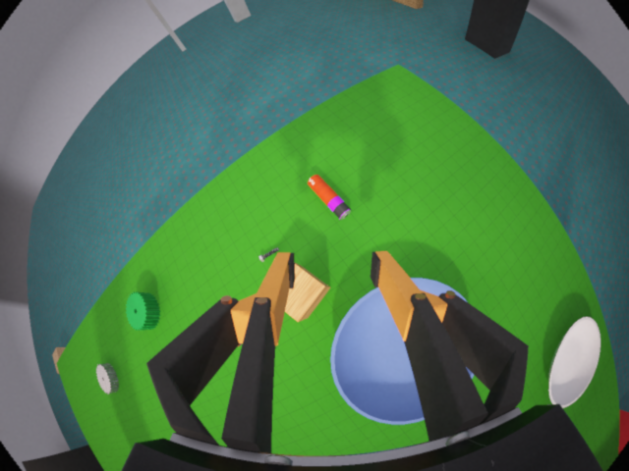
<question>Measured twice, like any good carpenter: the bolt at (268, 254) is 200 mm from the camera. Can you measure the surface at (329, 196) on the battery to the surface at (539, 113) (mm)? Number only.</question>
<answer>1533</answer>
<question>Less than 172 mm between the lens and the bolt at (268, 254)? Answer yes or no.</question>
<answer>no</answer>
